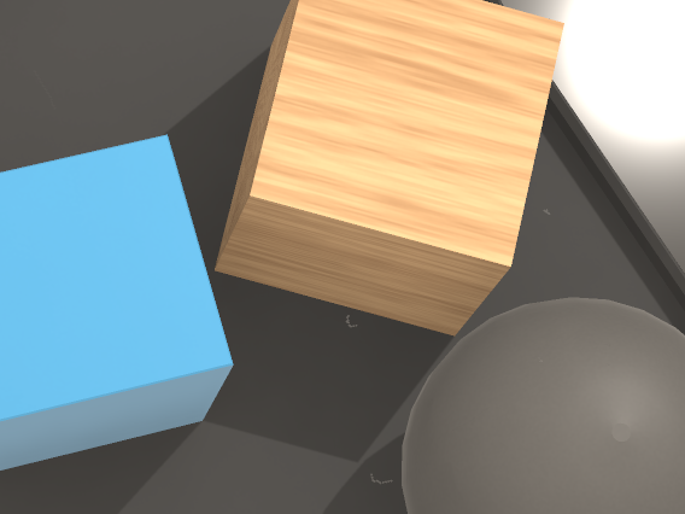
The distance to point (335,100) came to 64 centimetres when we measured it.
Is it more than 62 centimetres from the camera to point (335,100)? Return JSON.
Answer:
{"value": true}
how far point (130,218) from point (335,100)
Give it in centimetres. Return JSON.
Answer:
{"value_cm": 5}
